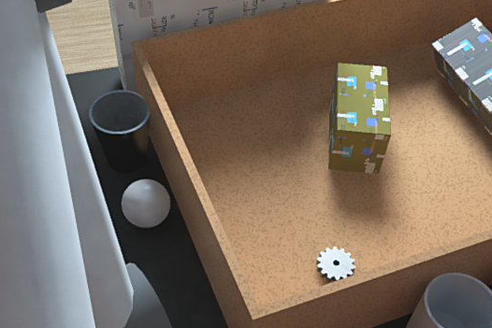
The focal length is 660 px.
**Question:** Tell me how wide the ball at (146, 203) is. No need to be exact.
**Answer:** around 0.05 m

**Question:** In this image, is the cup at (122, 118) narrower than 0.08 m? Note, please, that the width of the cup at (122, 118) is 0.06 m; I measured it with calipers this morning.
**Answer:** yes

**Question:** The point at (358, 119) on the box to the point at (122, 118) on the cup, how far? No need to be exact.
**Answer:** around 0.28 m

